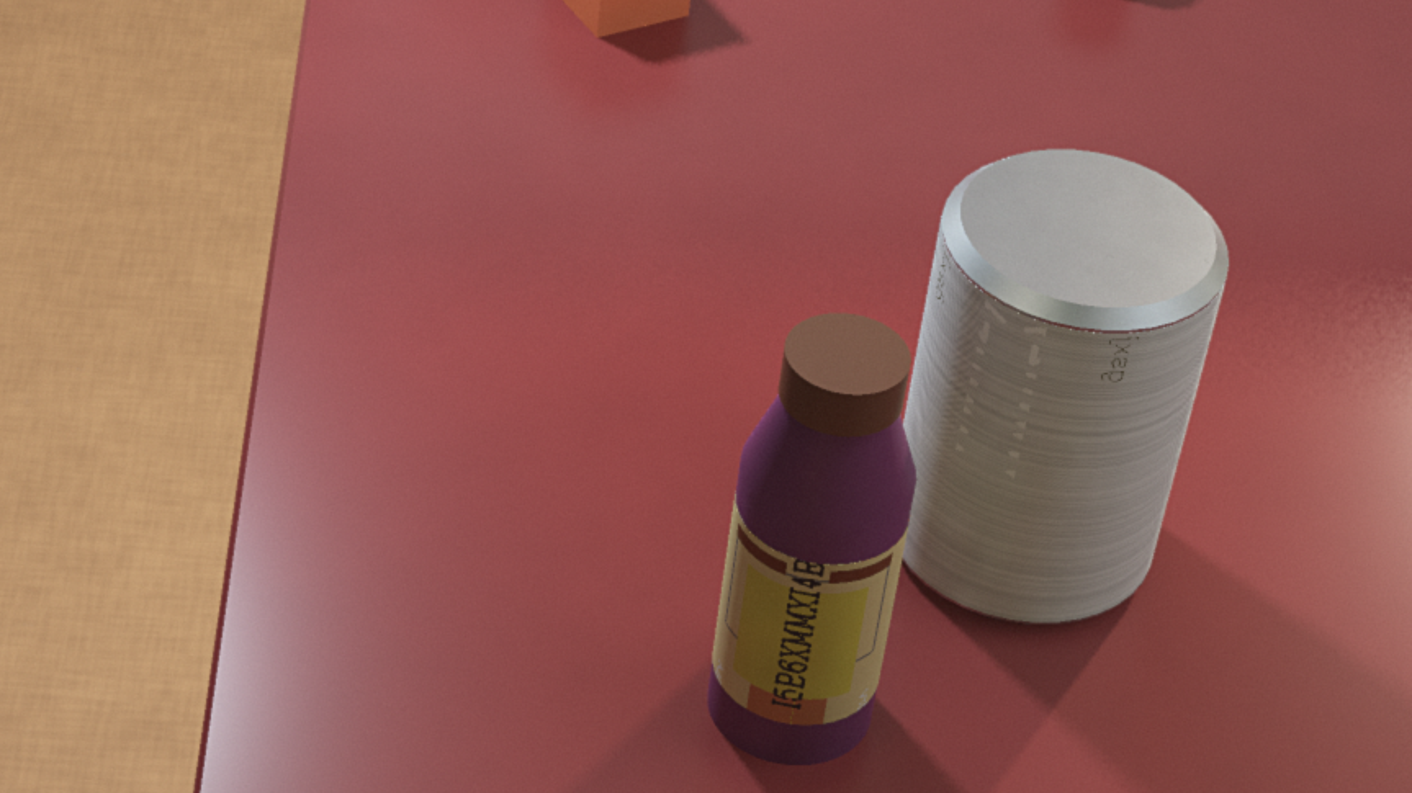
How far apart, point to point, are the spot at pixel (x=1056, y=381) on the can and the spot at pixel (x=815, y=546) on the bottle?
Around 3.2 inches

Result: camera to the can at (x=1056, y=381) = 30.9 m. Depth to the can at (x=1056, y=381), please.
About 30.9 inches, going by the photo. Is 30.9 m a typo?

